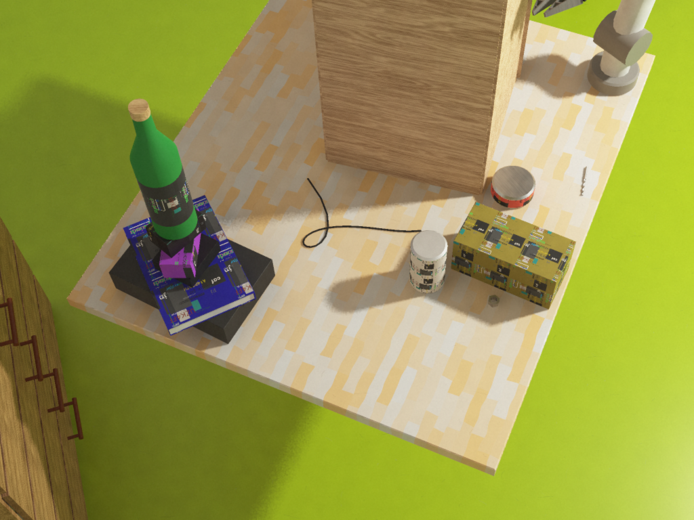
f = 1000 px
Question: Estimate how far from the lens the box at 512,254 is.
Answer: 1.78 m, roughly.

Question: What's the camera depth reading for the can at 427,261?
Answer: 1.76 m from the camera.

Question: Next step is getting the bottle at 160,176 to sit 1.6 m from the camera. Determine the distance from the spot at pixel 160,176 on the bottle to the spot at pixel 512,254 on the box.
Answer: That's roughly 0.64 m.

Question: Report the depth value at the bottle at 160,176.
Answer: Looks like 1.55 m.

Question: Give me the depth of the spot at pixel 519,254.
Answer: I'd estimate 1.78 m.

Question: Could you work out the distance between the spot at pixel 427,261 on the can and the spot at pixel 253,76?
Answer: About 0.67 m apart.

